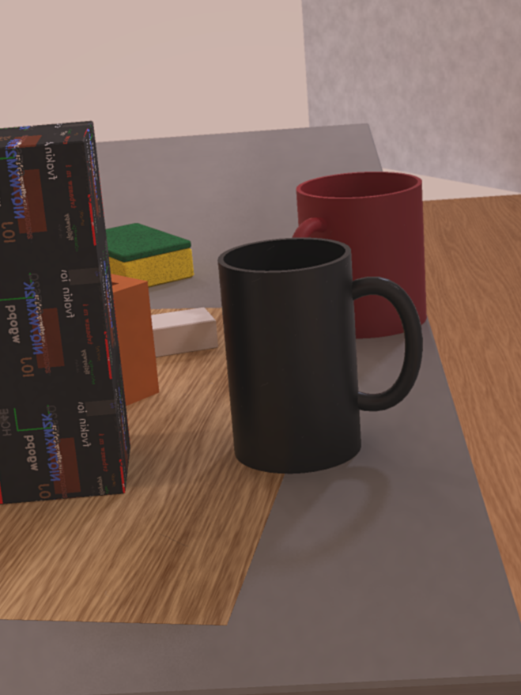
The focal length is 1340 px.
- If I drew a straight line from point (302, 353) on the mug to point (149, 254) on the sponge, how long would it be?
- 41.7 centimeters.
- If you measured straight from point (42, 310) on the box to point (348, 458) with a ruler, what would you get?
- 18.7 centimeters.
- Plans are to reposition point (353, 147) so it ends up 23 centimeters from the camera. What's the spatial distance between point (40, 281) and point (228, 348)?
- 11.2 centimeters.
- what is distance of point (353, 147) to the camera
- 164.9 centimeters.
